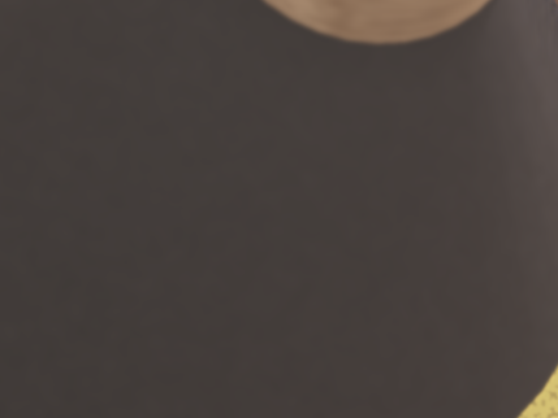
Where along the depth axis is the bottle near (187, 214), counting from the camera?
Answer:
27 cm
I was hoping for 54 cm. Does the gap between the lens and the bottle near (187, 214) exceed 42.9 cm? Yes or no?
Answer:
No
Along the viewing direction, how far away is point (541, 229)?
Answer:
29.4 cm
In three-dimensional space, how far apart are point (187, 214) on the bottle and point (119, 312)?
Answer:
1.5 cm
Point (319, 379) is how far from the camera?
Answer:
28.4 cm
